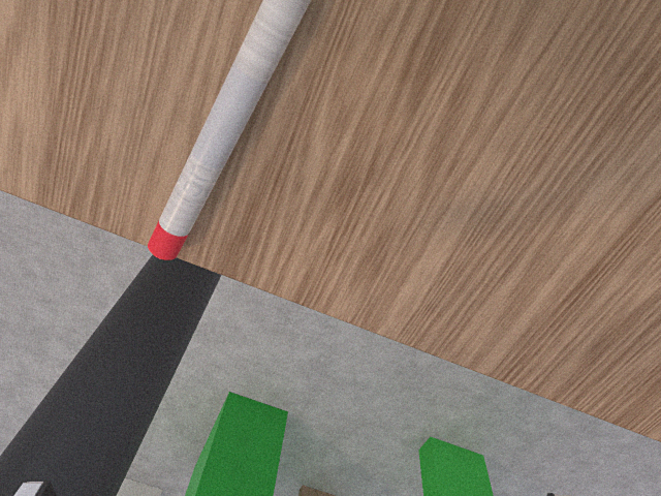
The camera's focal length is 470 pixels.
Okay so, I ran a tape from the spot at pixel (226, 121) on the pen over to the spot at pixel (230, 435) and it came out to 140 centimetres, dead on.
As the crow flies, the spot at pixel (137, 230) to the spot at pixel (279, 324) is 120.9 centimetres.
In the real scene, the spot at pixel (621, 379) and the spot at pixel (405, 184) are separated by 12.2 centimetres, point to point.
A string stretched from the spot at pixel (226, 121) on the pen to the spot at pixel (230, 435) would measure 140 centimetres.
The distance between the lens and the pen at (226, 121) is 13.3 centimetres.
